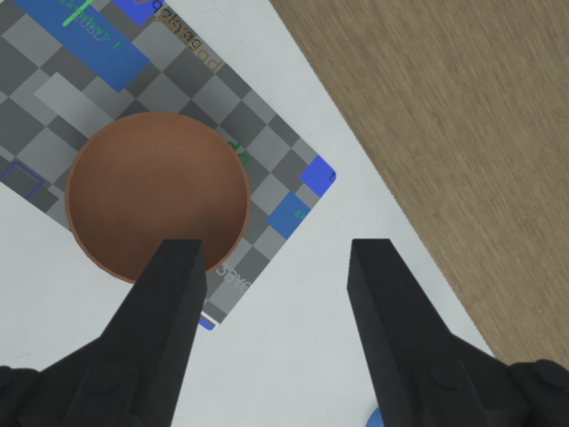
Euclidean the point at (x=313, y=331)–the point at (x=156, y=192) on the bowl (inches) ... 8.8
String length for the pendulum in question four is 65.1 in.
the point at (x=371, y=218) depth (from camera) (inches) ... 16.2
